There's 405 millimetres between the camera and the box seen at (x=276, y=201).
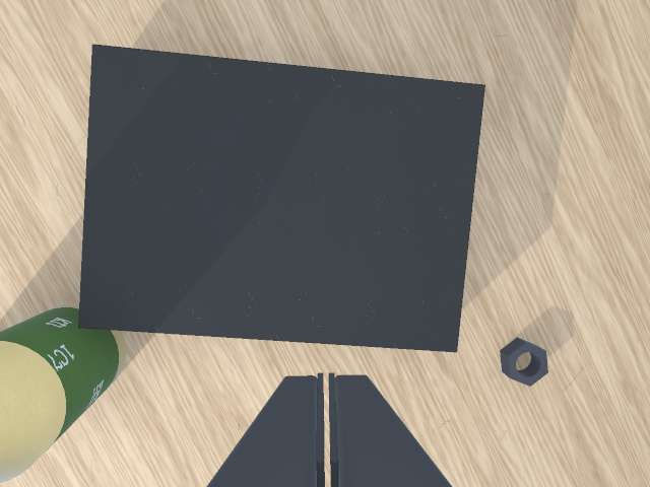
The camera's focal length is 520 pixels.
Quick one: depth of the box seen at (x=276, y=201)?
405 millimetres.

